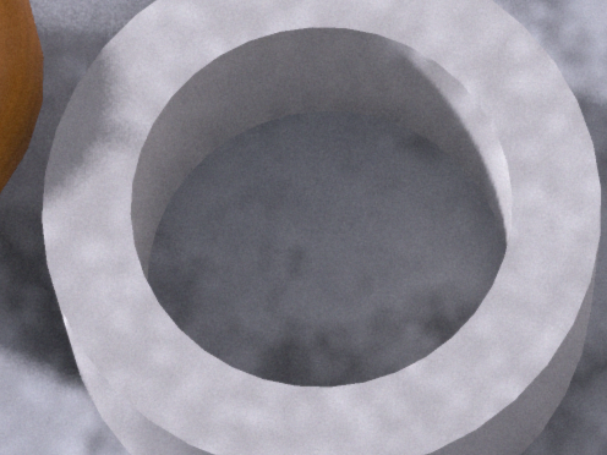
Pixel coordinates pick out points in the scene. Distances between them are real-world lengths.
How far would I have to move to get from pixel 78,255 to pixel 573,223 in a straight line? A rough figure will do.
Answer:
Approximately 4 in
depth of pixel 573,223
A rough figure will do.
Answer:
Approximately 31 in
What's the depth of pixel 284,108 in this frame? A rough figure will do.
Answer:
Approximately 33 in
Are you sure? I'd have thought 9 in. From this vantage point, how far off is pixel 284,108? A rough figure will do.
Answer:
Approximately 33 in
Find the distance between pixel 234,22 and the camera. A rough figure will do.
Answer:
Approximately 31 in
